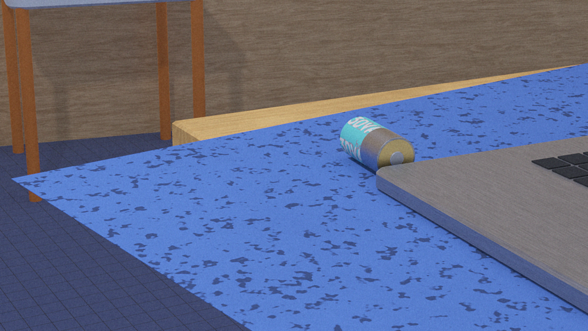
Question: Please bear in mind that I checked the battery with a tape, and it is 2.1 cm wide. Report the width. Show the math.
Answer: Physical size = 2.1 cm (from the question)
Answer: 2.1 cm
